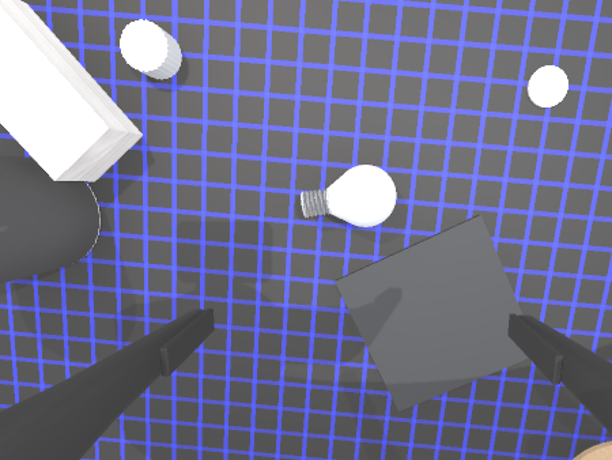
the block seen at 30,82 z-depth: 25 cm
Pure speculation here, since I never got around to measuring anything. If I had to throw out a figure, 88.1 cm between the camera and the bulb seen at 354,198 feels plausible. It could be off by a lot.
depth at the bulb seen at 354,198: 22.7 cm
